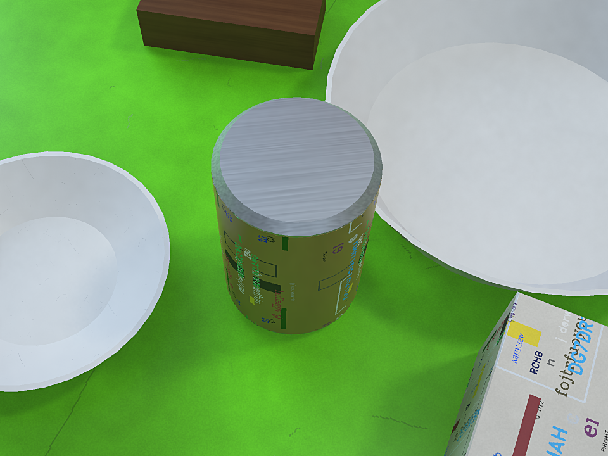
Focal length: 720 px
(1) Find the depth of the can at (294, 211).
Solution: 29.2 centimeters
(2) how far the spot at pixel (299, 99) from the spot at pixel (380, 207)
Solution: 8.4 centimeters
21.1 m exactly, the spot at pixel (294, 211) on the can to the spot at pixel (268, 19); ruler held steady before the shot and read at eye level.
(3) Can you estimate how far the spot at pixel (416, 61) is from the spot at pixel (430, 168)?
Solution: 8.9 centimeters
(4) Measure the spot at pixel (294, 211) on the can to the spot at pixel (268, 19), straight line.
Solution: That 21.1 m doesn't fit this picture. I'd estimate 21.1 centimeters.
